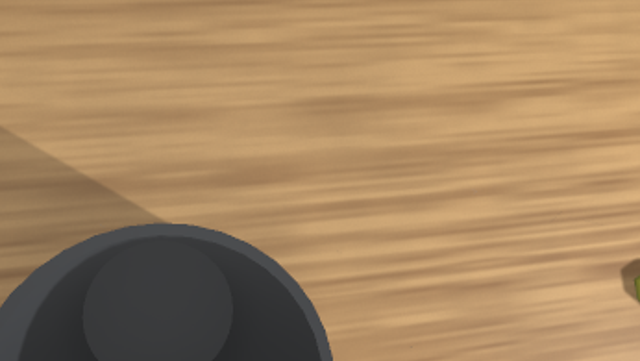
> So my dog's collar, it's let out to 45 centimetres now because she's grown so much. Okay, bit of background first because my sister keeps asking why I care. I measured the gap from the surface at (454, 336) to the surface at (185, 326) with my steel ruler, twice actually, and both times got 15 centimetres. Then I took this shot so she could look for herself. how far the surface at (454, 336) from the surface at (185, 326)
15 centimetres
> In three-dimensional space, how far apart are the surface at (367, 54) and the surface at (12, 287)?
22 centimetres
